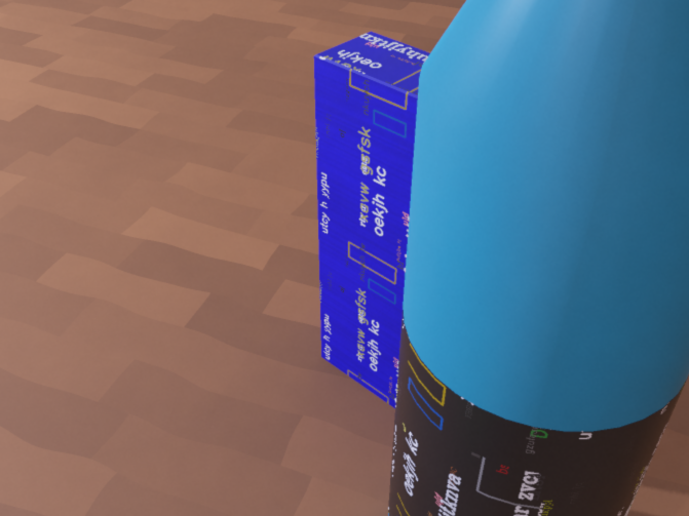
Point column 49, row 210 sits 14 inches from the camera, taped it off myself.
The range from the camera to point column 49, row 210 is 14 inches.
